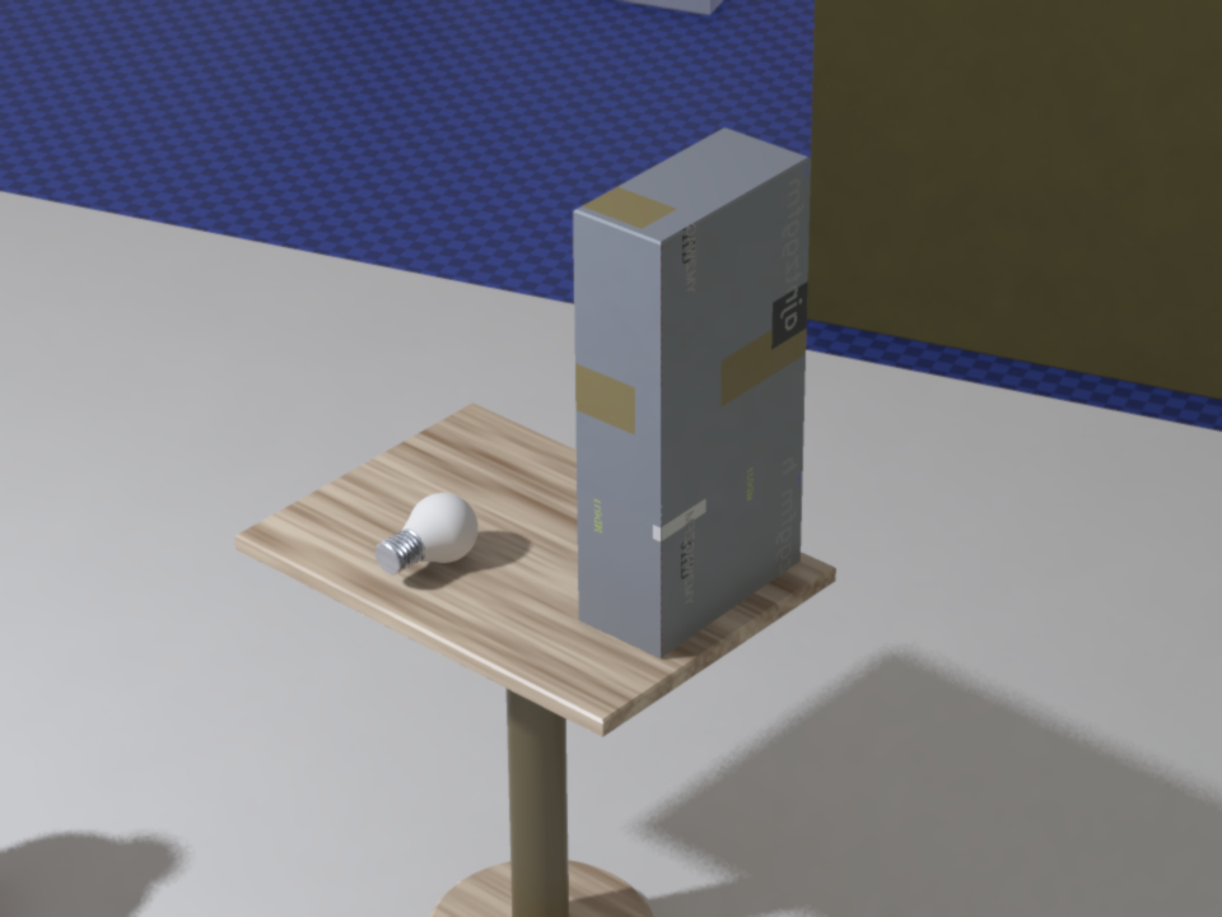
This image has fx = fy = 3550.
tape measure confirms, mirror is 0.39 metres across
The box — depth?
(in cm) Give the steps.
Actual size: about 18.7 cm
Edges: (680, 644), (693, 145)
Apparent size = sqrt((693 - 680)^2 + (644 - 145)^2) = 499 px
Distance from the camera = focal length * actual size / apparent size = 3550 * 18.7 / 499 = 133.0 cm
